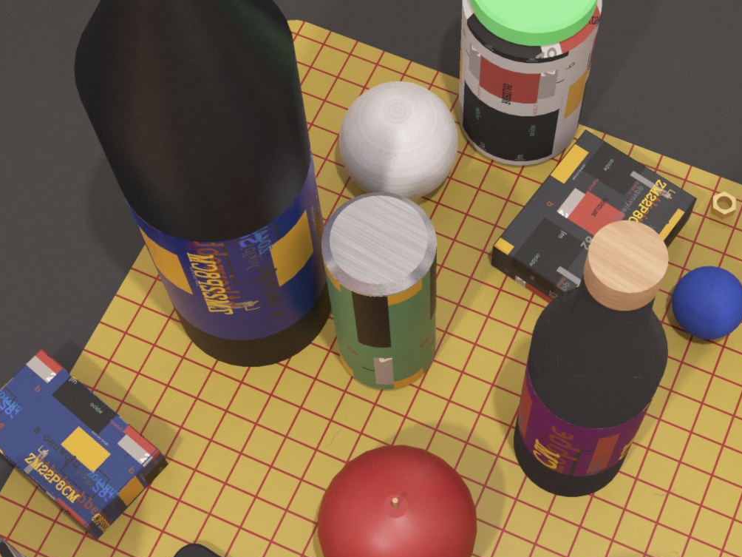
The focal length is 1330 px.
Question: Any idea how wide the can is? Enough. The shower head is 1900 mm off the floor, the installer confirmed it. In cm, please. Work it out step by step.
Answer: Depth ≈ 62.8 cm
Endpoints: (329, 291), (435, 291)
Span in pixels = 435 - 329 = 106 px
Real span = depth · span in pixels / focal length = 62.8 · 106 / 1330 = 5.0 cm
